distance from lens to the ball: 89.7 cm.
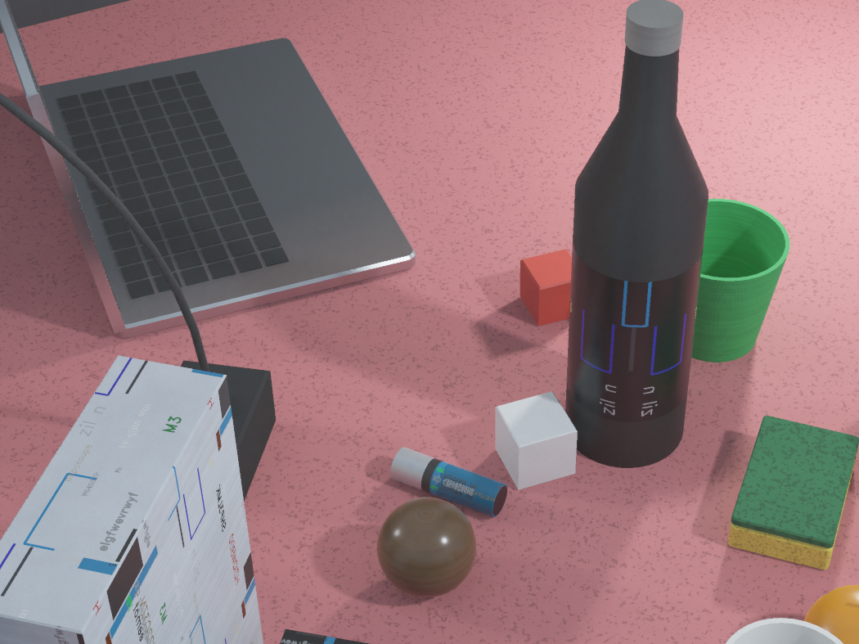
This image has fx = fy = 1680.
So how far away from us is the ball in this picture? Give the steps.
Depth ≈ 89.7 cm (given)
Answer: 89.7 cm
